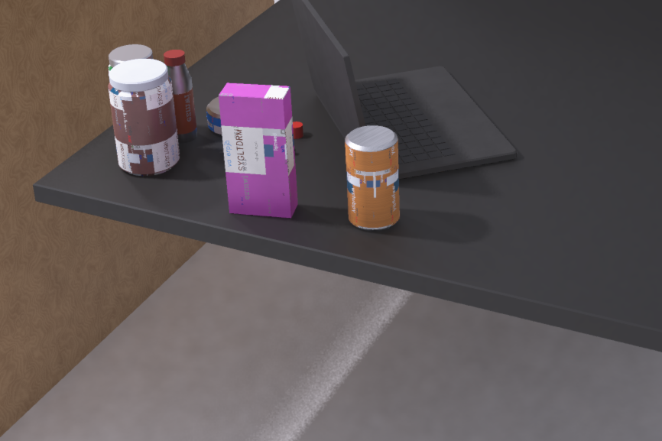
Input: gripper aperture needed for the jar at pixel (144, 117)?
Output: approximately 0.09 metres
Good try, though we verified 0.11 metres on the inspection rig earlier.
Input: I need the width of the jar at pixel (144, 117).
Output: 0.11 metres
